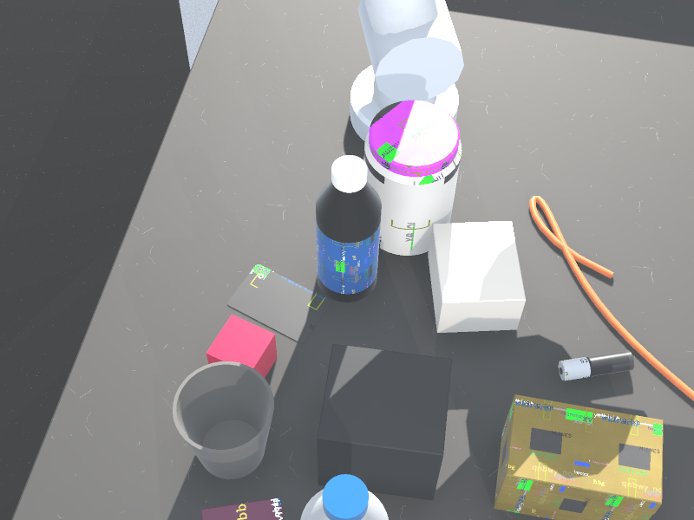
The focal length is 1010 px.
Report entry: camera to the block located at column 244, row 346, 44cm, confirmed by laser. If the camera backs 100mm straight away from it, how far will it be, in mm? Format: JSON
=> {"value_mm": 540}
